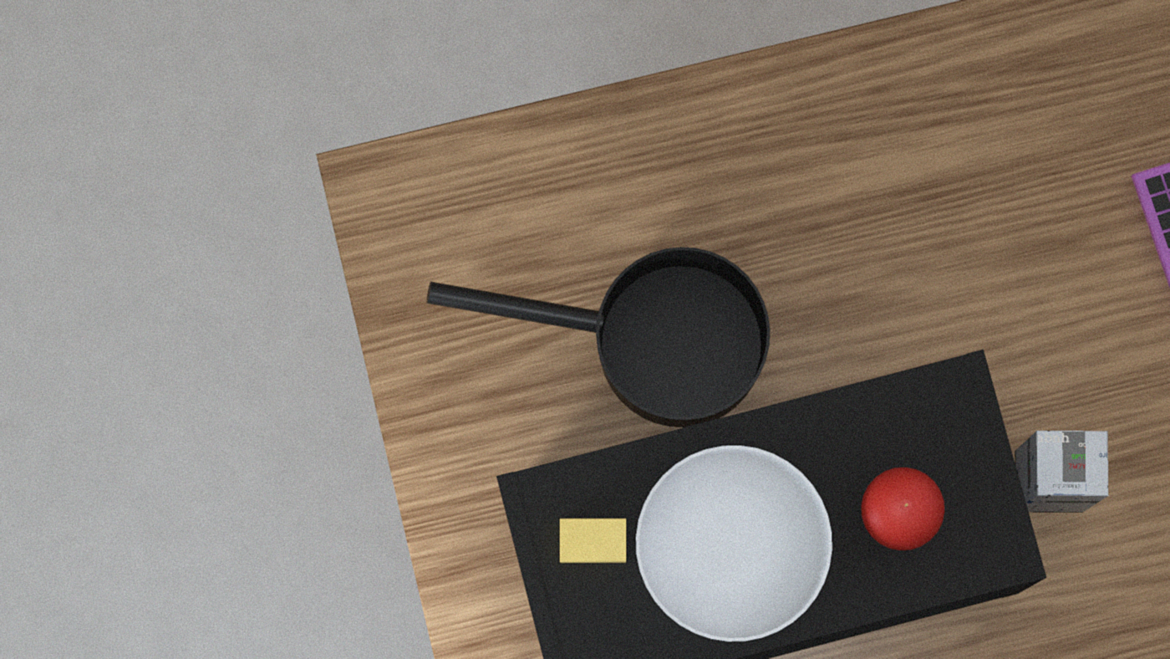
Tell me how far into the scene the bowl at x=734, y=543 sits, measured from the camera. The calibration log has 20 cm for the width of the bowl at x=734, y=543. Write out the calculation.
Actual span ≈ 20.0 cm (as stated)
Edges: (636, 543), (831, 543)
Span in the image = 831 − 636 = 195 px
Focal length ≈ 3690 px
Distance = focal length × actual span / span in the image = 3690 × 20.0 / 195 = 378.5 cm
